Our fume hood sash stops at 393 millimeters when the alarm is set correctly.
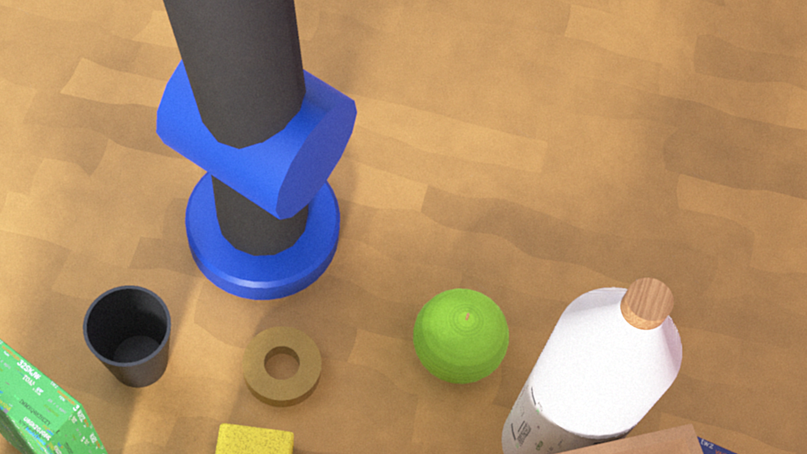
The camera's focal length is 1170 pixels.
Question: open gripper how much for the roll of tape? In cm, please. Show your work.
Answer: Distance from the camera ≈ 102.9 cm
Edges: (243, 366), (321, 366)
Apparent size = 321 − 243 = 78 px
Physical size = distance from the camera × apparent size ÷ focal length = 102.9 × 78 ÷ 1170 = 6.9 cm
